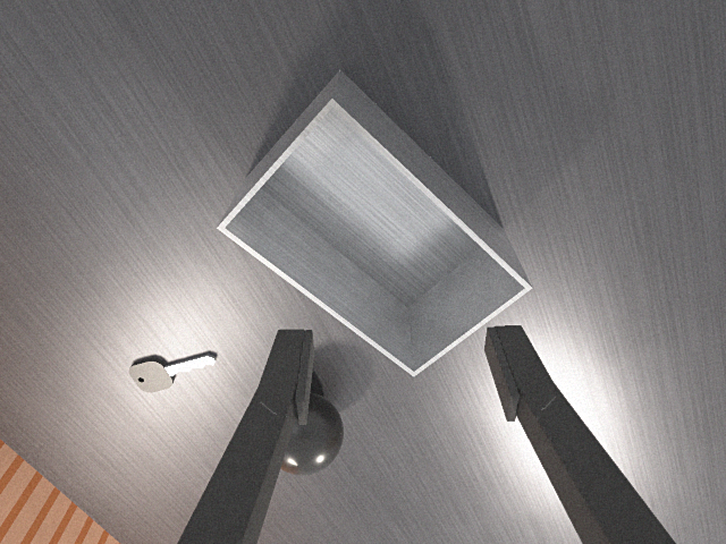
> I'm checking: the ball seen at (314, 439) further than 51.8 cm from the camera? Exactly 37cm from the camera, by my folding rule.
nope
